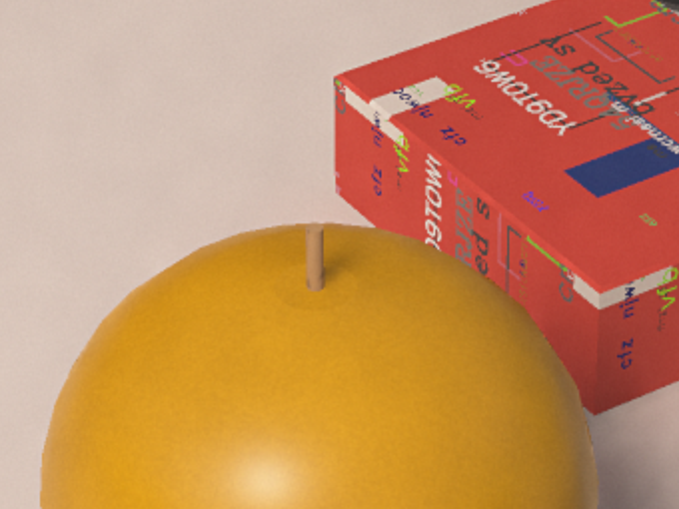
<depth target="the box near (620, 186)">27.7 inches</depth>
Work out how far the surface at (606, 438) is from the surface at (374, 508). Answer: 5.7 inches
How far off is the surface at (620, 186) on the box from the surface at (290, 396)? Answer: 6.6 inches
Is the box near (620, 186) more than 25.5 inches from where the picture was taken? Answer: yes
